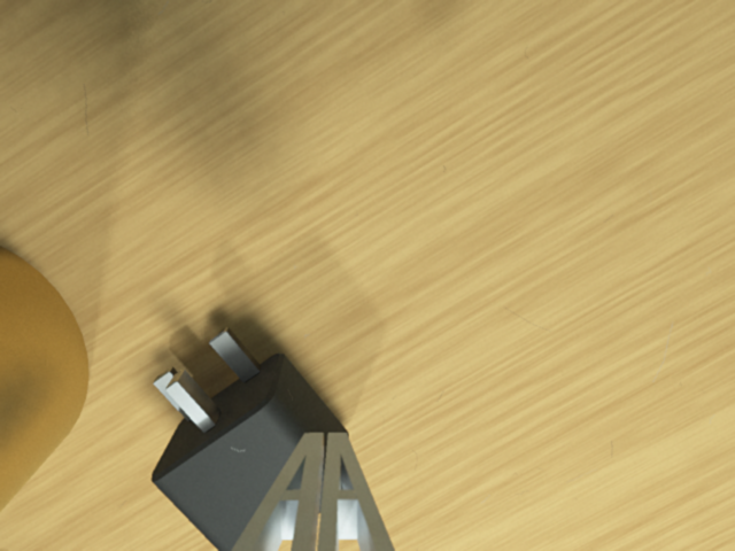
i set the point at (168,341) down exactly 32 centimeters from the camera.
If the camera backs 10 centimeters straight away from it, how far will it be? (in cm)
42 centimeters
